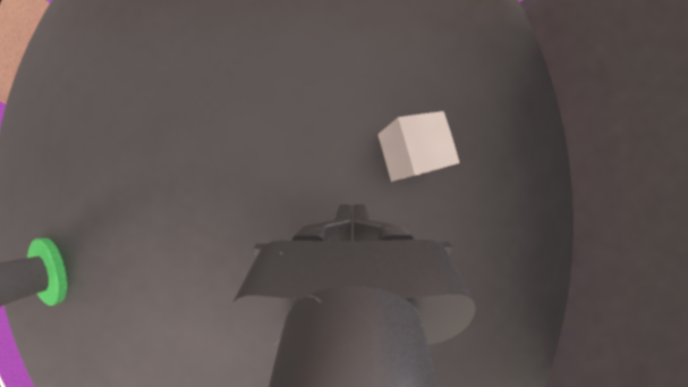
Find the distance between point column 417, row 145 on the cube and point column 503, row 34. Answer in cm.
36.9 centimetres
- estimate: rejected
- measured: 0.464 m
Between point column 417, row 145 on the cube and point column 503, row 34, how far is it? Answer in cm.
46.4 centimetres
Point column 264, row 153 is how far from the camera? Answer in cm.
29 centimetres
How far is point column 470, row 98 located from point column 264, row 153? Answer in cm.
34.4 centimetres
